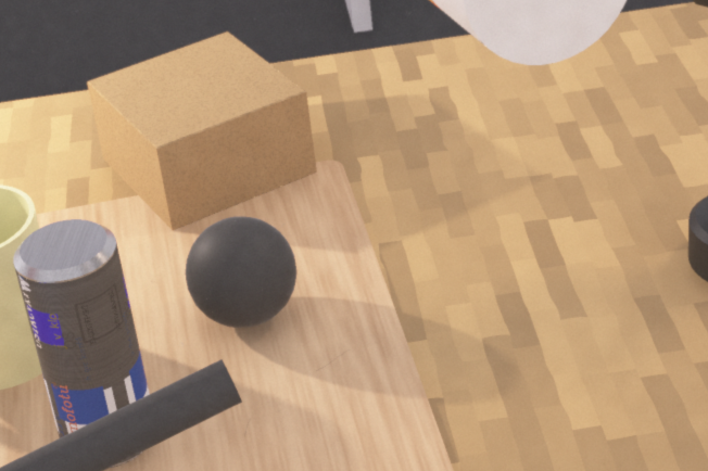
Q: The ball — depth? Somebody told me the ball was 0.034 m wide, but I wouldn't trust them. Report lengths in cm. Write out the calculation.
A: True size ≈ 6.5 cm
Endpoints: (201, 311), (280, 232)
Size in the image = √((280 - 201)² + (311 - 232)²) = 112 px
Focal length ≈ 1560 px
Distance from the camera = focal length · true size / size in the image = 1560 · 6.5 / 112 = 90.5 cm
